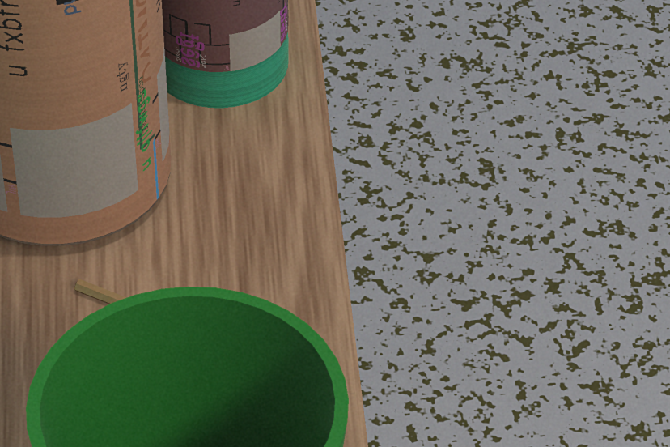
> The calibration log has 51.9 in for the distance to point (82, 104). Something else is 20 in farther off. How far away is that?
71.9 in.
